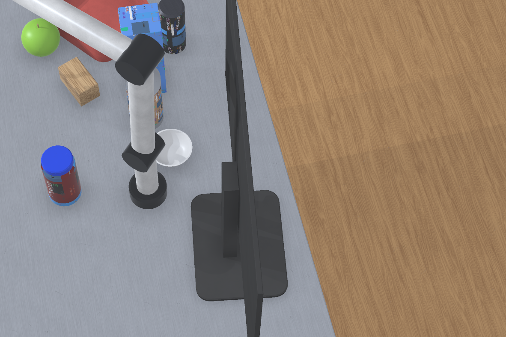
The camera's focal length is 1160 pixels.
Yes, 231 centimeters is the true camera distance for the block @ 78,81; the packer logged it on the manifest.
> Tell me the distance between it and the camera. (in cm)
231 centimeters
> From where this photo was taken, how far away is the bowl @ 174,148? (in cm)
~228 centimeters
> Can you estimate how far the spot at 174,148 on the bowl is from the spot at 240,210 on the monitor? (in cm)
~37 centimeters
